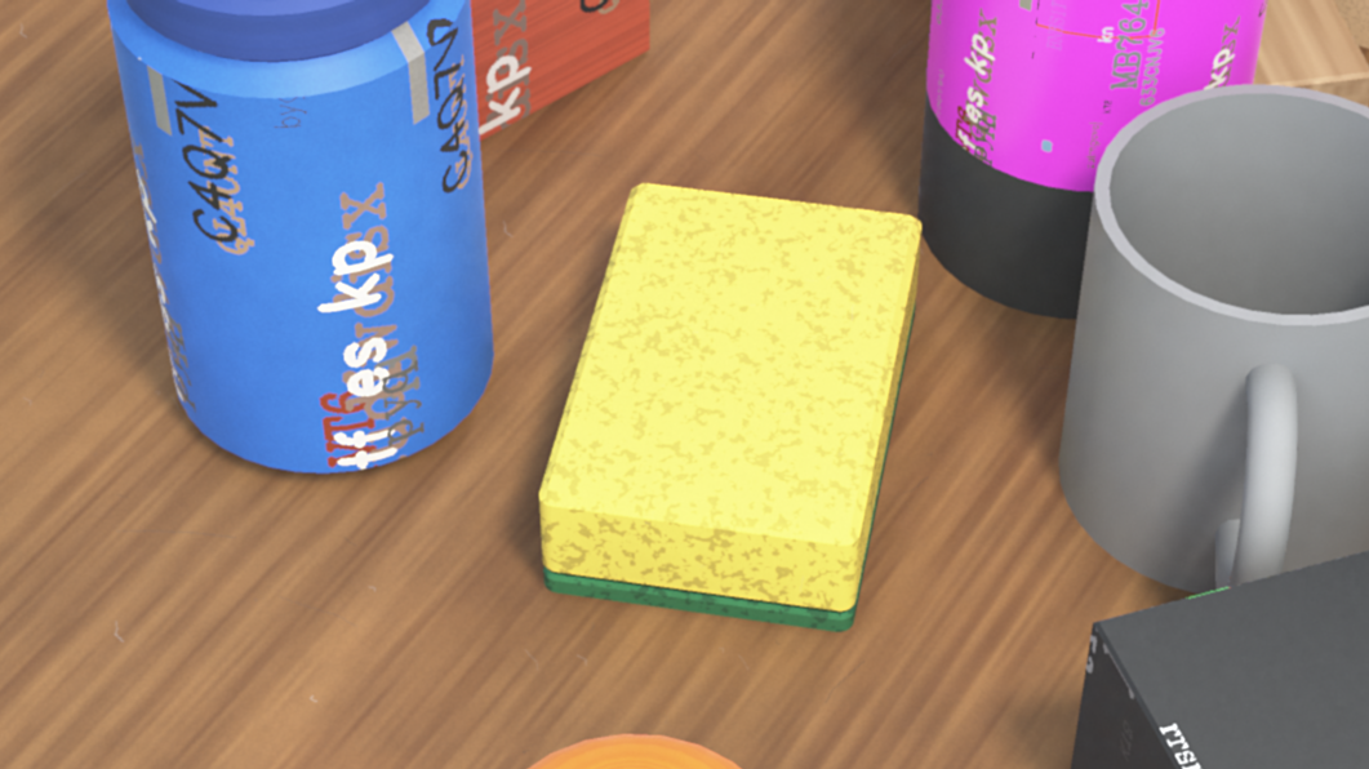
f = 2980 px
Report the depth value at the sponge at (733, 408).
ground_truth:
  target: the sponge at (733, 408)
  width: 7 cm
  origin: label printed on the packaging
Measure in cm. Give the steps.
True size ~ 7.0 cm (as stated)
Opposite edges: (576, 373), (890, 435)
Size in pixels = sqrt((890 - 576)**2 + (435 - 373)**2) = 320 px
Distance = focal length * true size / size in pixels = 2980 * 7.0 / 320 = 65.2 cm
